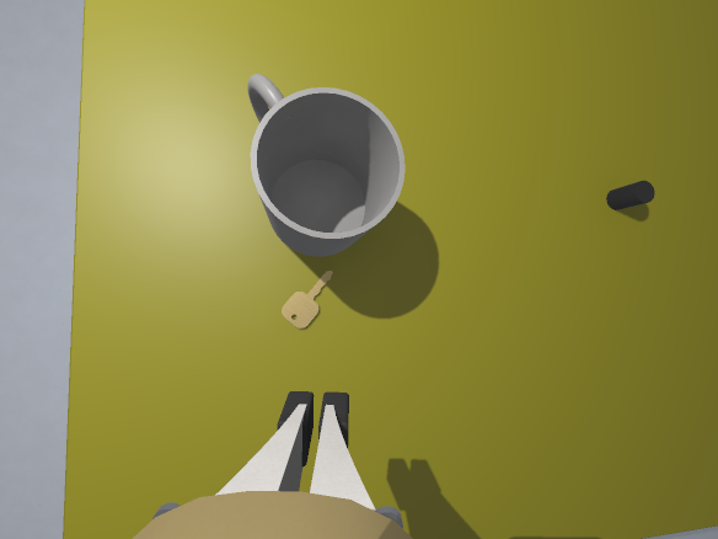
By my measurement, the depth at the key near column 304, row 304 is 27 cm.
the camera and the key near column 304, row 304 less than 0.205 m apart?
nope
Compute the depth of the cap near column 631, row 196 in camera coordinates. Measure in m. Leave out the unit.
0.308
